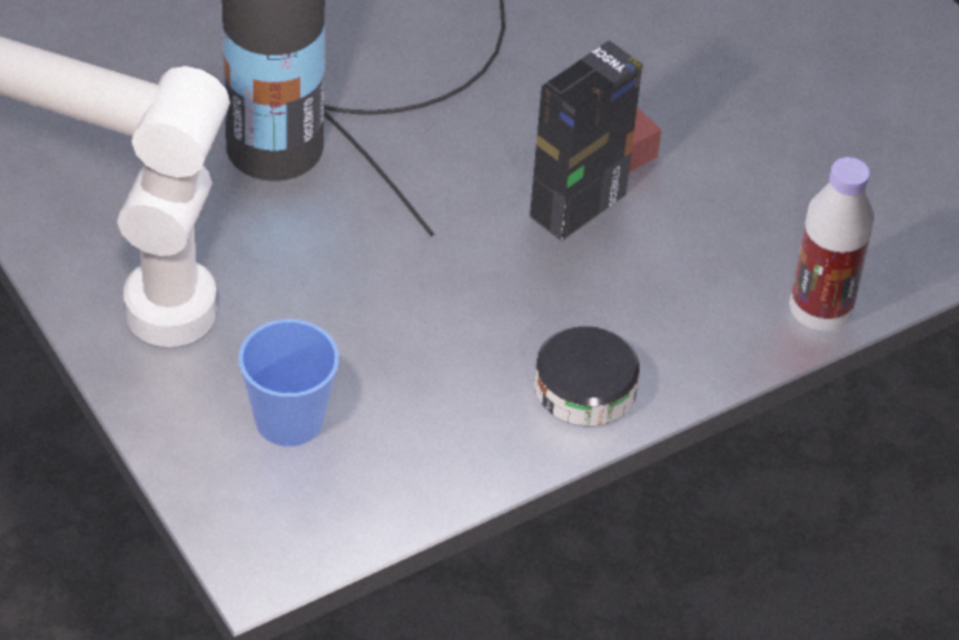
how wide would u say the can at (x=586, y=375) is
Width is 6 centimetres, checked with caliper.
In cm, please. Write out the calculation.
Actual span ≈ 6.0 cm (from the question)
So the width is 6.0 cm.
